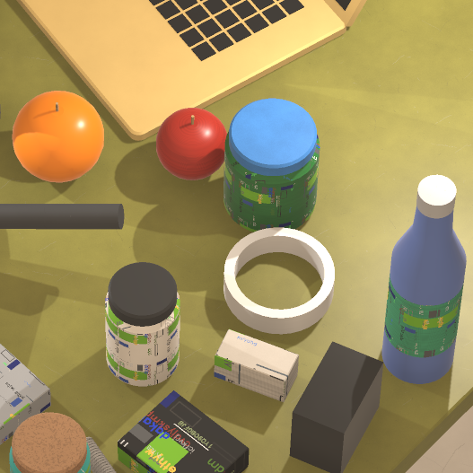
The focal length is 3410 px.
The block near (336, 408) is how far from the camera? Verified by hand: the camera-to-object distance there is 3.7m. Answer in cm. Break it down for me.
Distance: about 370.0 cm (from the question)
No estimate is needed, so the answer is 370.0 cm.
